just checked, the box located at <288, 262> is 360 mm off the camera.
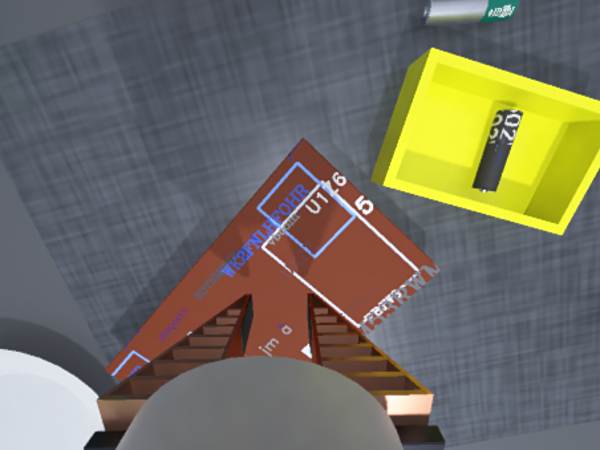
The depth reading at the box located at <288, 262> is 360 mm.
